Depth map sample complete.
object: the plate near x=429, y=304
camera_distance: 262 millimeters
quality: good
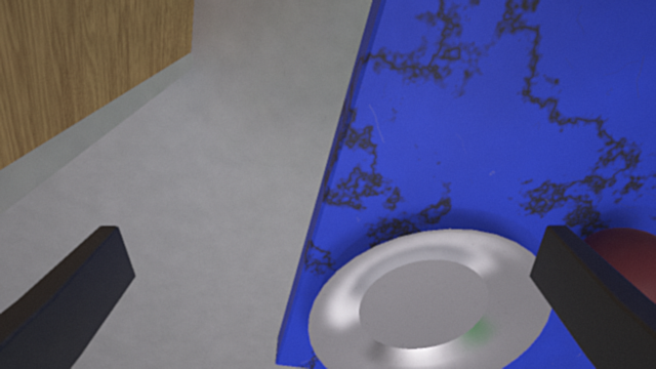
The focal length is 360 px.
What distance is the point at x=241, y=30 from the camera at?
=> 975 millimeters
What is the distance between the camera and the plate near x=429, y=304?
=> 262 millimeters
